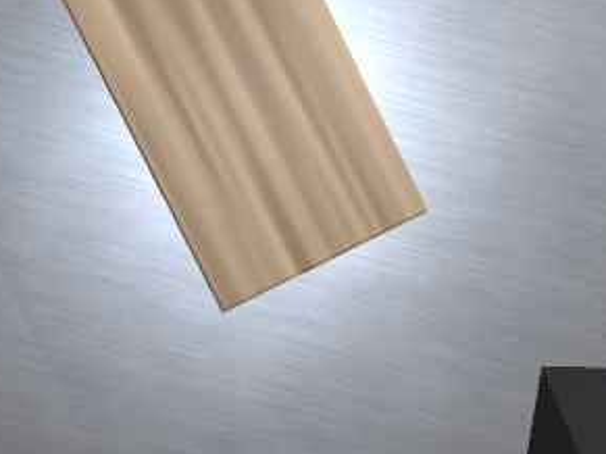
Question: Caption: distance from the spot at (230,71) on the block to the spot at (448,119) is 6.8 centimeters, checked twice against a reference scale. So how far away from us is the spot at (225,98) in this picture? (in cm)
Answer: around 24.6 centimeters

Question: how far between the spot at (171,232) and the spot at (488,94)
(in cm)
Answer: around 8.5 centimeters

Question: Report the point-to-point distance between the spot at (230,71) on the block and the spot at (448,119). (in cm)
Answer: 6.8 centimeters

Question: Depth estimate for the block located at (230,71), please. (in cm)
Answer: around 24.5 centimeters

